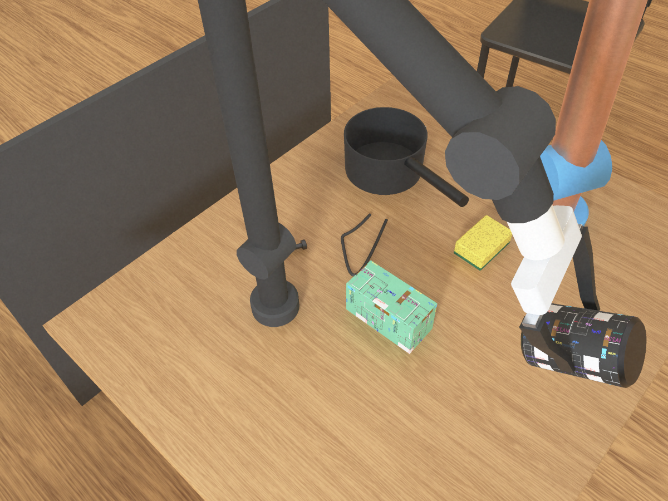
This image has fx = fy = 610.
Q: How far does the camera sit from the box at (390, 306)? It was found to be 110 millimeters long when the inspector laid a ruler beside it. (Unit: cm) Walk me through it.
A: Actual span = 11.0 cm (your figure)
Opposite edges: (352, 278), (428, 332)
Apparent span = sqrt((428 - 352)^2 + (332 - 278)^2) = 93 px
Distance from the camera = focal length * actual span / apparent span = 610 * 11.0 / 93 = 72.2 cm
